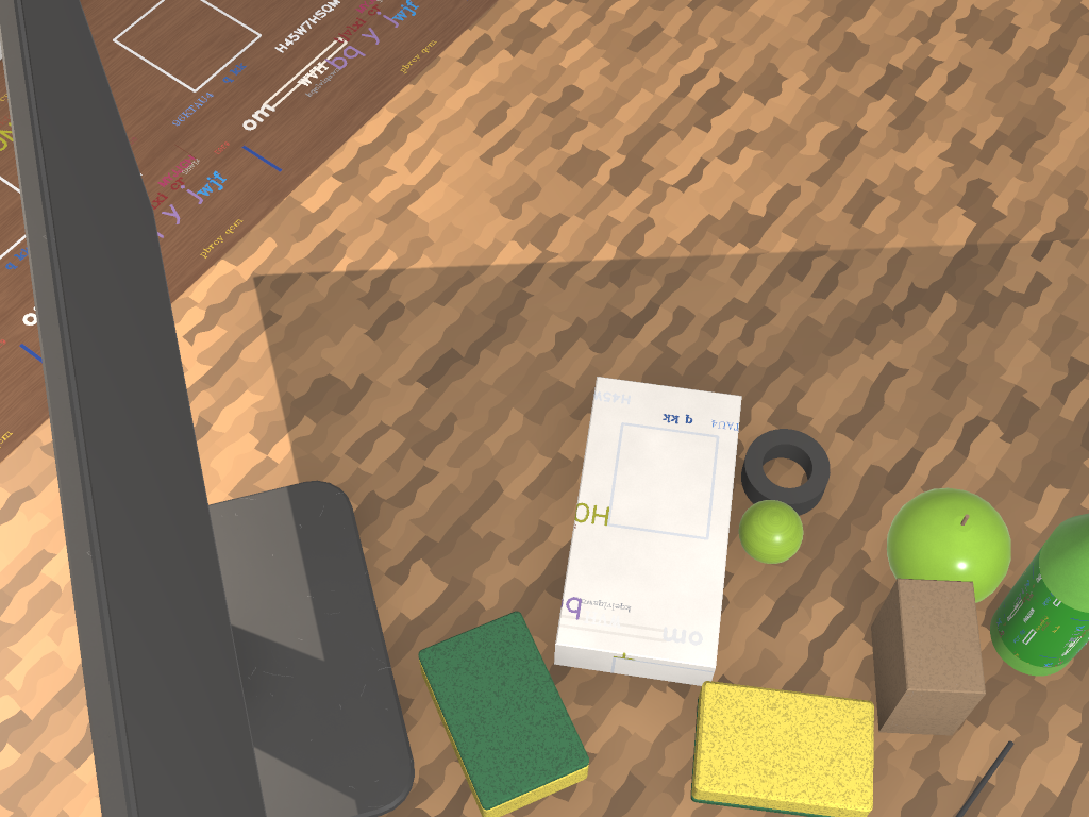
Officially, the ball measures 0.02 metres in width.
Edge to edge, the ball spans 0.02 metres.
